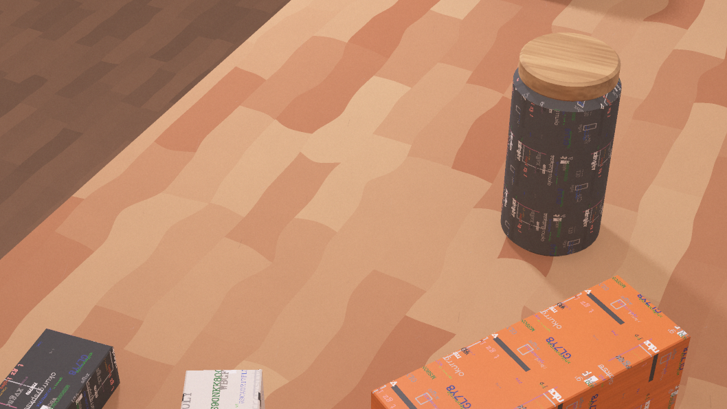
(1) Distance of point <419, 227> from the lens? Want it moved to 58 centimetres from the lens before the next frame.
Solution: 91.7 centimetres.
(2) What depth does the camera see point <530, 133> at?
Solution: 82.7 centimetres.
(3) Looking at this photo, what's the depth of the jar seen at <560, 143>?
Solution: 82 centimetres.
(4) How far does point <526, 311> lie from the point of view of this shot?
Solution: 84.5 centimetres.
